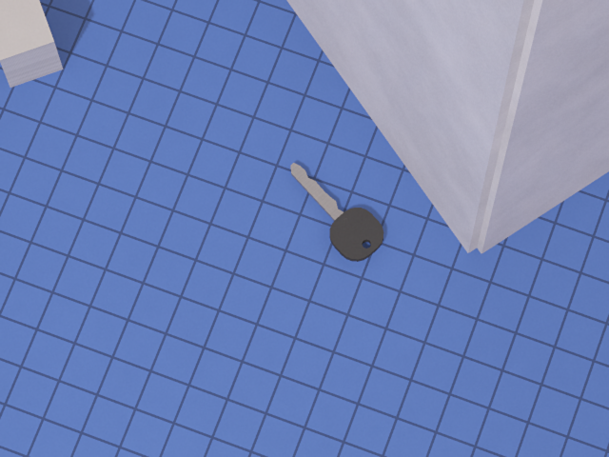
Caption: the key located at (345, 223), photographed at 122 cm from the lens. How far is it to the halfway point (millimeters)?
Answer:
610 millimetres
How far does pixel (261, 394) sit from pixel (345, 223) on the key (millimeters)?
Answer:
~109 millimetres
